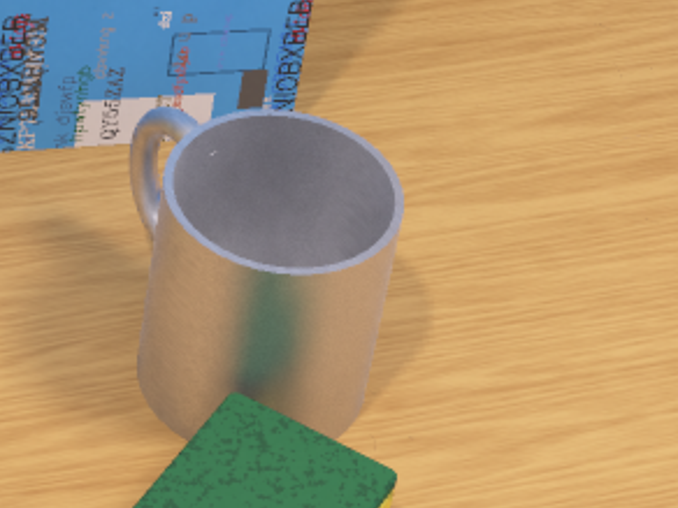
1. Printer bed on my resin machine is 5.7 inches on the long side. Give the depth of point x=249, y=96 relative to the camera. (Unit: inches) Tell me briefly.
Point x=249, y=96 has a depth from the camera of 46.3 inches.
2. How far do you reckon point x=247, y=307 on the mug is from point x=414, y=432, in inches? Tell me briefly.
Between point x=247, y=307 on the mug and point x=414, y=432, the distance is 3.8 inches.
